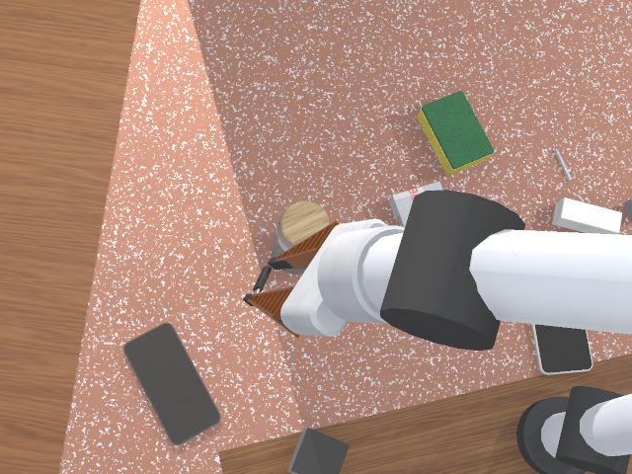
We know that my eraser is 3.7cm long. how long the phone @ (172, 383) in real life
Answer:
roughly 14.8cm
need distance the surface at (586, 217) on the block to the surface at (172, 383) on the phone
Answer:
roughly 61cm
